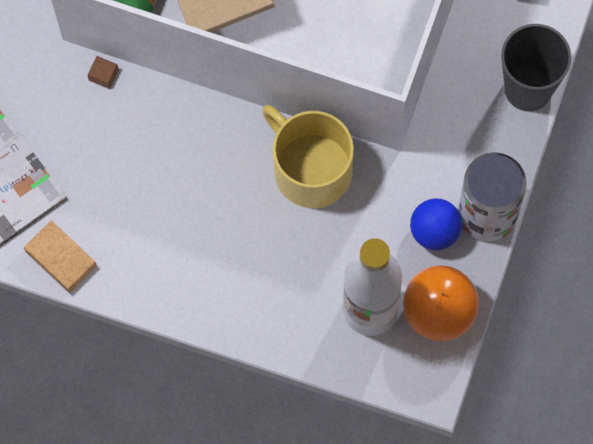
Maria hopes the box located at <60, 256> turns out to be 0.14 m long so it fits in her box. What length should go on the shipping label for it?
0.07 m.
